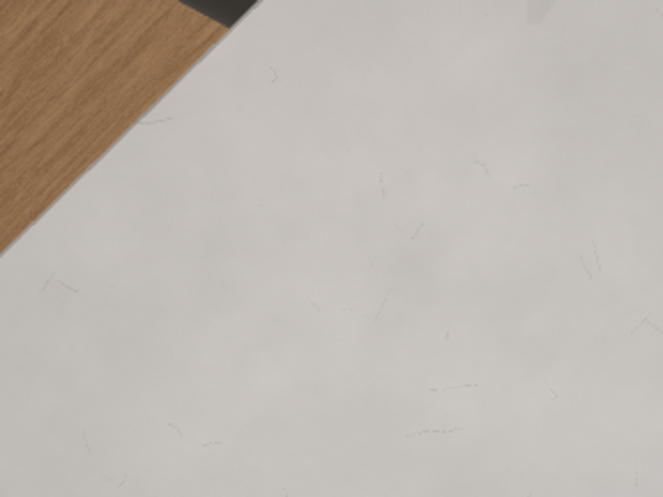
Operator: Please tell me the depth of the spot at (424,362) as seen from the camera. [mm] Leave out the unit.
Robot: 265
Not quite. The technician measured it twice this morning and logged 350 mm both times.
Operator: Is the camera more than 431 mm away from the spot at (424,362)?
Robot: Nope
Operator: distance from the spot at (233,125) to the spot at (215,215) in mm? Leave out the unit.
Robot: 53
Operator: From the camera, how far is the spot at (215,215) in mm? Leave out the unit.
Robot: 352
